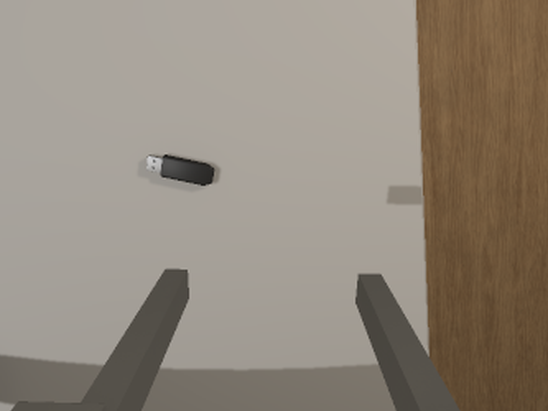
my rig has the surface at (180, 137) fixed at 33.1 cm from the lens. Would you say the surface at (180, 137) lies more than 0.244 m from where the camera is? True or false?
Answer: True.
